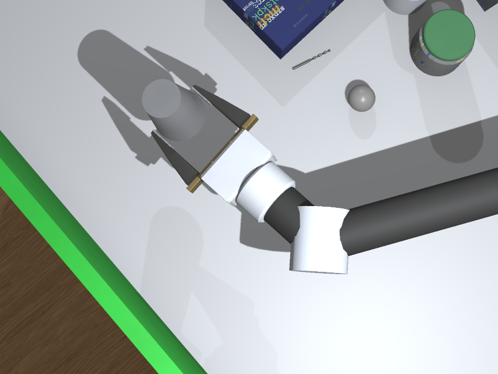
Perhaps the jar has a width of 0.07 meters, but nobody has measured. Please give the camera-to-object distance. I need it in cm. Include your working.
Real size ≈ 7.8 cm
Edges: (422, 23), (462, 61)
Size in the image = √((462 − 422)² + (61 − 23)²) = 55 px
Focal length ≈ 1020 px
Depth = focal length × real size / size in the image = 1020 × 7.8 / 55 = 144.7 cm
